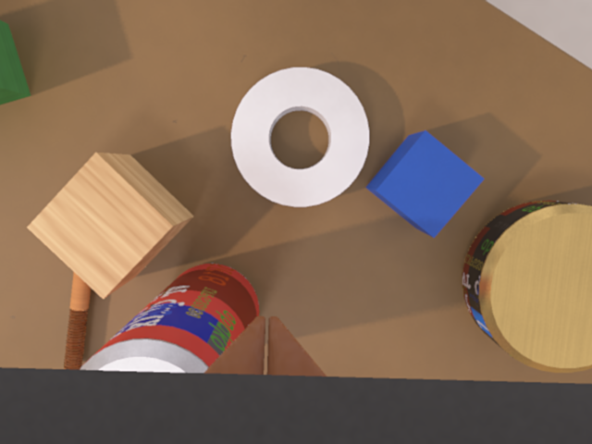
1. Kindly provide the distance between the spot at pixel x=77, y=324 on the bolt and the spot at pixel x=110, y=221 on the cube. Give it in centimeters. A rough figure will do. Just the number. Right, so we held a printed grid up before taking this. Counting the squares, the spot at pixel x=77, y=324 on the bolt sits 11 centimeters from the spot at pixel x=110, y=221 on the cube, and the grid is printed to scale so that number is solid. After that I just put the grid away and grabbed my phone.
11
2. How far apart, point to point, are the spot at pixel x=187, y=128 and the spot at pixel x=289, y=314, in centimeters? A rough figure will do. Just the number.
16
